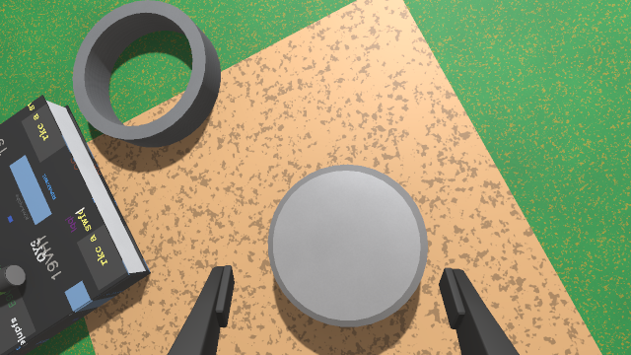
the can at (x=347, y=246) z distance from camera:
8.4 in
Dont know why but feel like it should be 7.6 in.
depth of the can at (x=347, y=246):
8.4 in
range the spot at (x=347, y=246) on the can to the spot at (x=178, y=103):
5.4 in
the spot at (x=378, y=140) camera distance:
10 in
